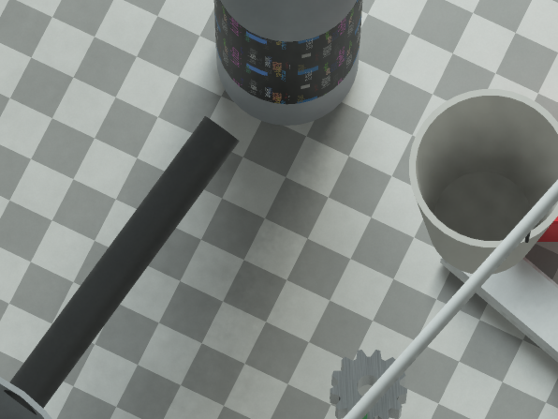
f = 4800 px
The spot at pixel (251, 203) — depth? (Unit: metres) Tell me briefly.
The spot at pixel (251, 203) sits about 2.53 m away.
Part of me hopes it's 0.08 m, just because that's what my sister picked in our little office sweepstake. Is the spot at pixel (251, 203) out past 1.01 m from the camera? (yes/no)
yes
